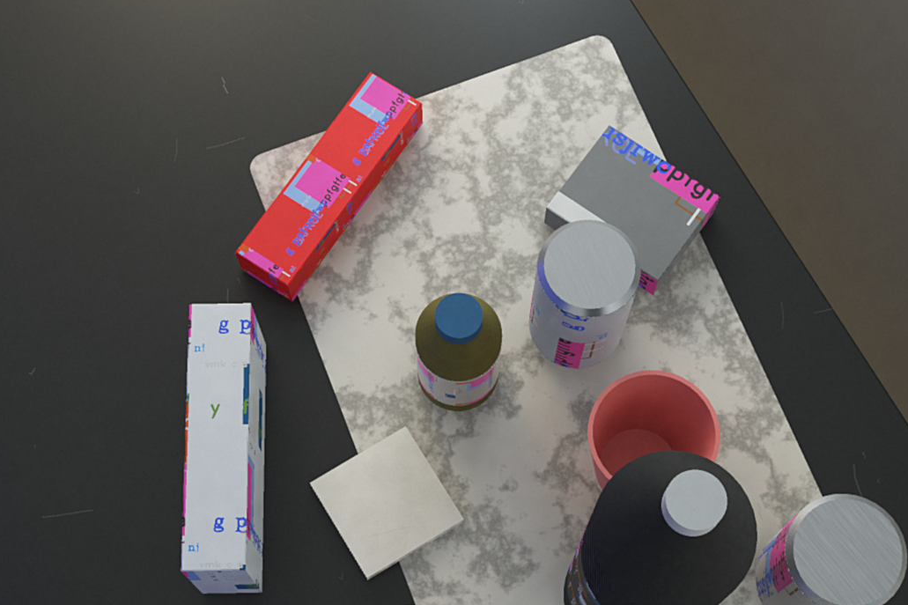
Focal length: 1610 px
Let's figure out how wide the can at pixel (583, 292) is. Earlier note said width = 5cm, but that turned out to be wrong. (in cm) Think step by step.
Depth ≈ 102.1 cm
Edge pixels: (535, 282), (630, 306)
Span in the image = √((630 − 535)² + (306 − 282)²) = 98 px
Physical span = depth × span in the image / focal length = 102.1 × 98 / 1610 = 6.2 cm
